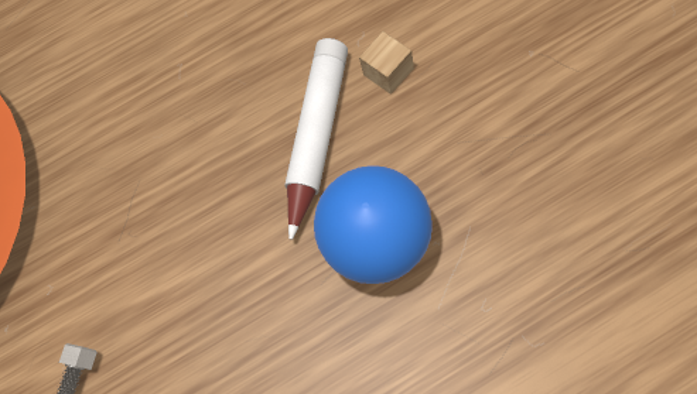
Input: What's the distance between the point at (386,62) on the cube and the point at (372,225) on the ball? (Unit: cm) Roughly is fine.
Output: Approximately 11cm.
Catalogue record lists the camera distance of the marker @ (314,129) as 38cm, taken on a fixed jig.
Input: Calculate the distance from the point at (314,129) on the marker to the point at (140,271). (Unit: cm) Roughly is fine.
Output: Approximately 12cm.
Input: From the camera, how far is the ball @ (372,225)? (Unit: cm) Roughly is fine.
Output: Approximately 32cm.
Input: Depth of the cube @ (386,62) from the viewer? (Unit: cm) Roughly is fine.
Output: Approximately 38cm.
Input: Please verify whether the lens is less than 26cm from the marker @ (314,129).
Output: Nope.
